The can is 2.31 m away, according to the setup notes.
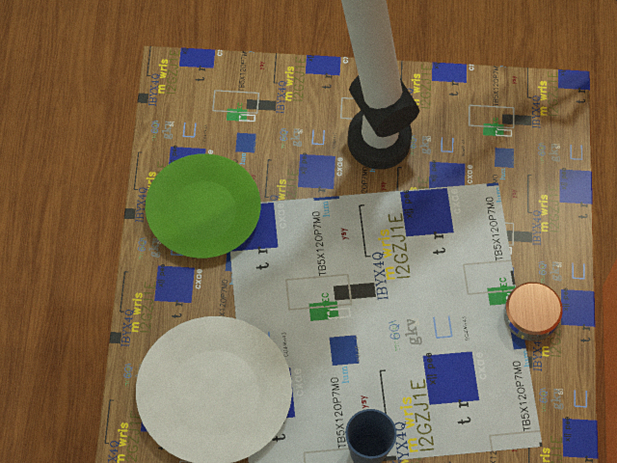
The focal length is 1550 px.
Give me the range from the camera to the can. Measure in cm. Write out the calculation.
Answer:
Distance = 231.0 cm (from the question)
No estimate is needed, so the answer is 231.0 cm.
